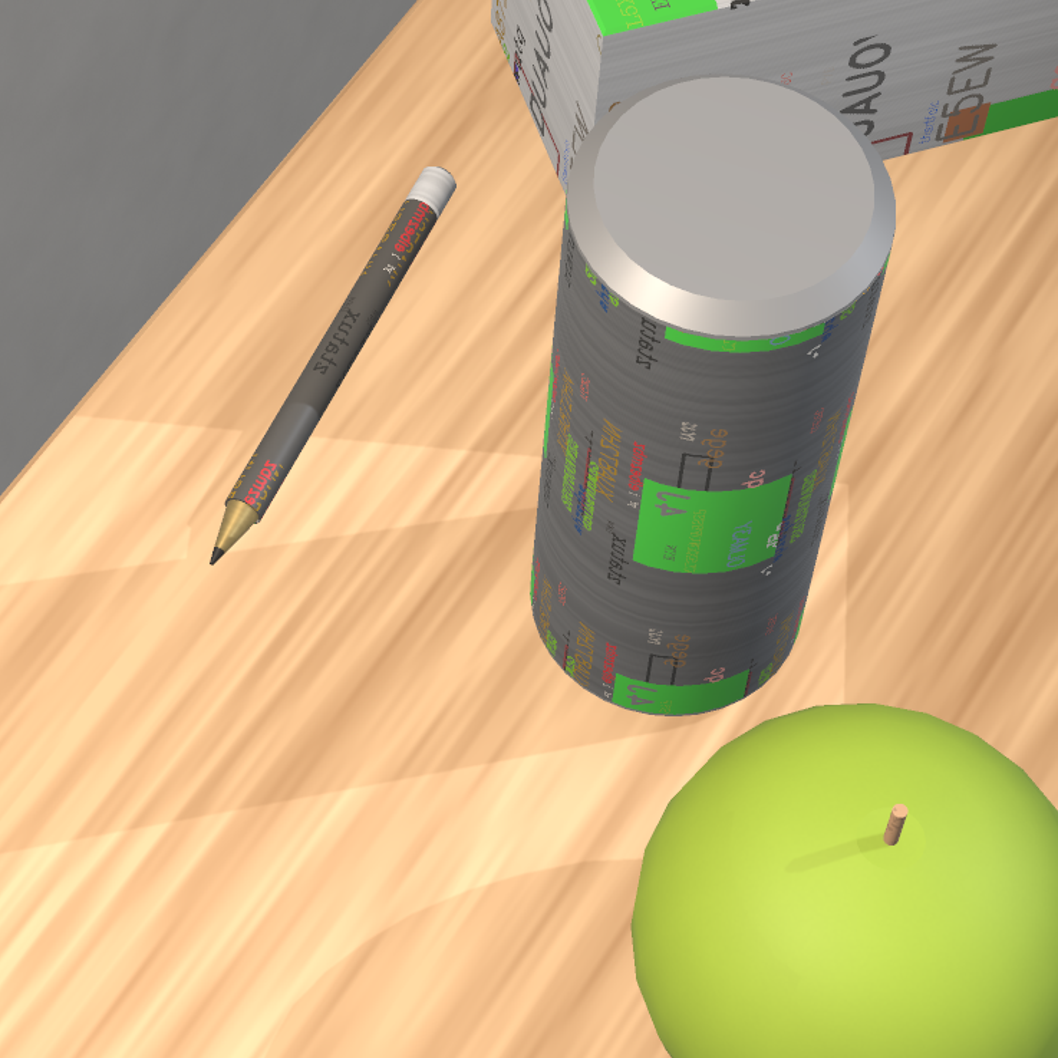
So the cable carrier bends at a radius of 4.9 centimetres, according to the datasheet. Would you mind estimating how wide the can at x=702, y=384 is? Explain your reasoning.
Depth: about 53.2 cm
Edges: (551, 360), (848, 429)
Apparent size = sqrt((848 - 551)^2 + (429 - 360)^2) = 305 px
Focal length: about 3150 px
True size = depth * apparent size / focal length = 53.2 * 305 / 3150 = 5.2 cm
